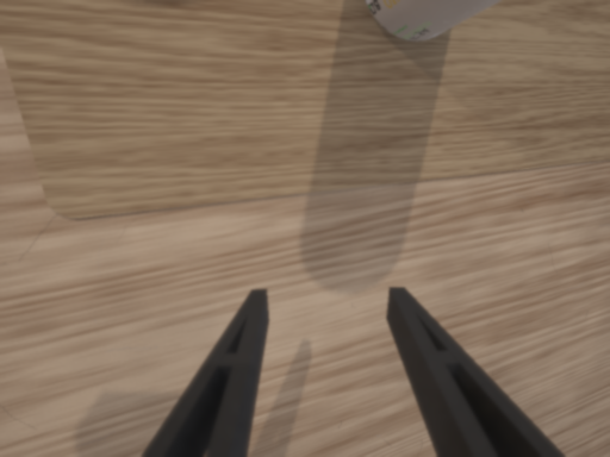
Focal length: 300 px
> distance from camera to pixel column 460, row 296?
17.8 cm.
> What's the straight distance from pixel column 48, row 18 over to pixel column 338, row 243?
13.5 cm.
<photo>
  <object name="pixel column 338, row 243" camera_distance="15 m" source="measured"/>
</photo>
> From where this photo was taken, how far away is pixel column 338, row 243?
It looks closer to 14.7 cm, so I'd double-check that 15 m.
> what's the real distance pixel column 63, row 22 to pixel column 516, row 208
22.4 cm.
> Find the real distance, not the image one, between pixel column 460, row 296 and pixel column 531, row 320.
6.9 cm.
